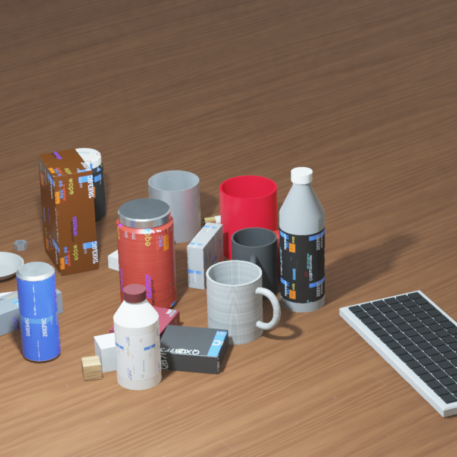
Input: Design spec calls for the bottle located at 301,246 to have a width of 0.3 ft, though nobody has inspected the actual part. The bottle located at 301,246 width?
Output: 0.2 ft
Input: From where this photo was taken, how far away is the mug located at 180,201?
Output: 8.6 ft
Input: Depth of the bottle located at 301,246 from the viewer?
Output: 7.9 ft
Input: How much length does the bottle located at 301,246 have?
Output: 0.7 ft
